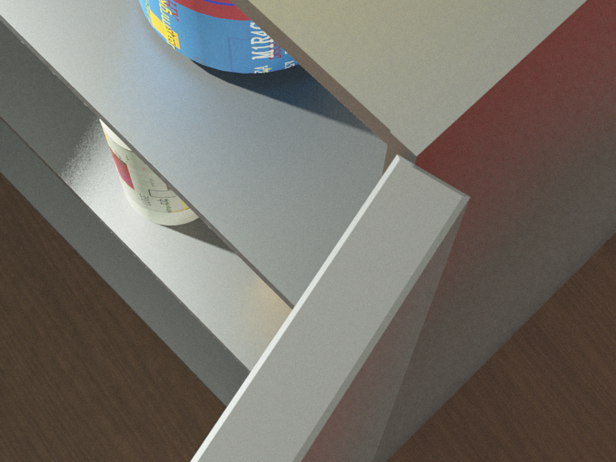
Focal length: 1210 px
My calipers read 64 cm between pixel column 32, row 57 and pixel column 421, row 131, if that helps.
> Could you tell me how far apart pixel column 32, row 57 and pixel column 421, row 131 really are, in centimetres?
64
